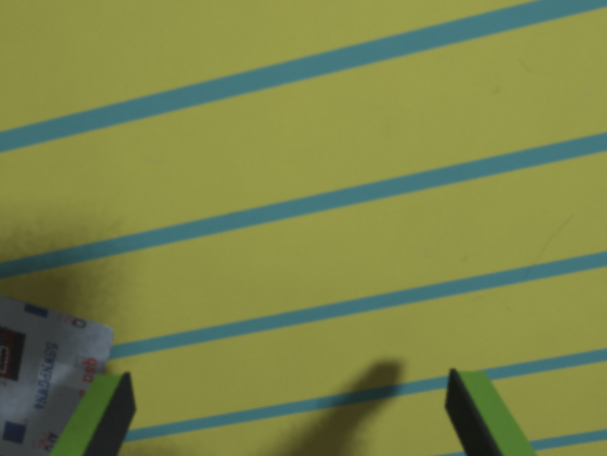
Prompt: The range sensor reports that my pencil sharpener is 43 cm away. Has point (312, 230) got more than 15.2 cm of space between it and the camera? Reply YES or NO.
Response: NO.

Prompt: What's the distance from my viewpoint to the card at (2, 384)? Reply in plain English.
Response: Looks like 14.2 cm.

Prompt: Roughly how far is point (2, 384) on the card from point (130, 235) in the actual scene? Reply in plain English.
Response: Somewhere around 7.2 cm.

